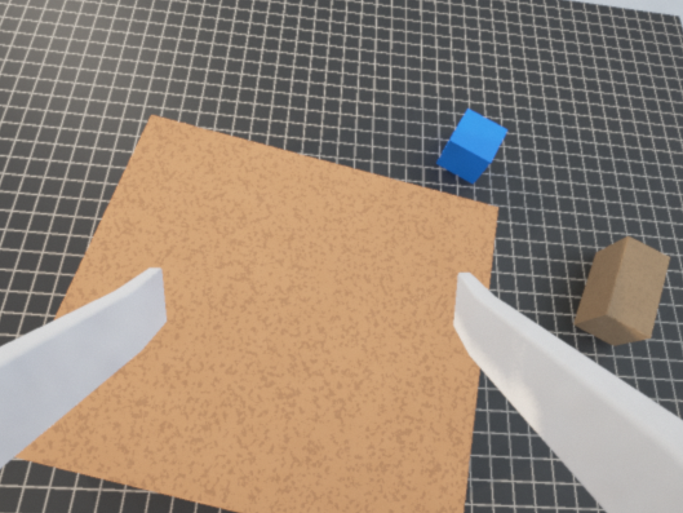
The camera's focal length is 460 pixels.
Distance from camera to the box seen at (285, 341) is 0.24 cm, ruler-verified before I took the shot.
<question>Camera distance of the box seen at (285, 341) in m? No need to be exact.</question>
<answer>It looks closer to 0.24m, so I'd double-check that 0.24 cm.</answer>
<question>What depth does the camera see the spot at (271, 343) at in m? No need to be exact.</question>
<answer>About 0.24m from the camera.</answer>
